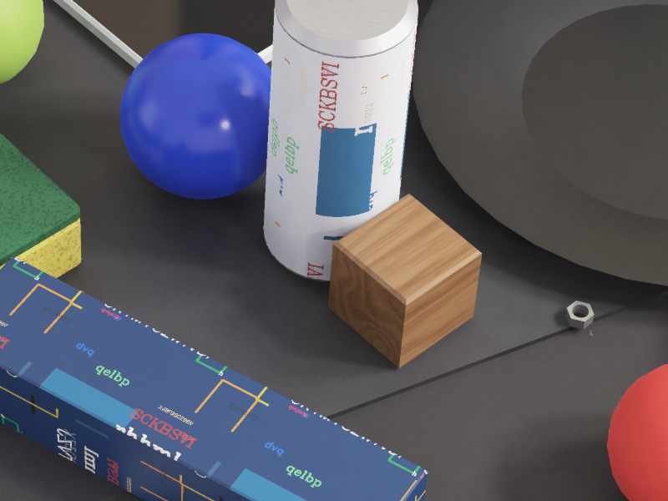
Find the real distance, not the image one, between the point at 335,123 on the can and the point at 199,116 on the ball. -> around 7.3 cm
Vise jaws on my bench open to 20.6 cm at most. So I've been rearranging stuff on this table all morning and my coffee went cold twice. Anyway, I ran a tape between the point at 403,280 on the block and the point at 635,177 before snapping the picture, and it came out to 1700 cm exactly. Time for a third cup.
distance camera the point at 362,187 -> around 106.5 cm
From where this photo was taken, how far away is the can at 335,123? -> around 103.6 cm
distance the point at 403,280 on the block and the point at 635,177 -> I think there's been a mix-up: it looks like 14.1 cm, not 1700 cm.
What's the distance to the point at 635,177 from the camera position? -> around 115.1 cm
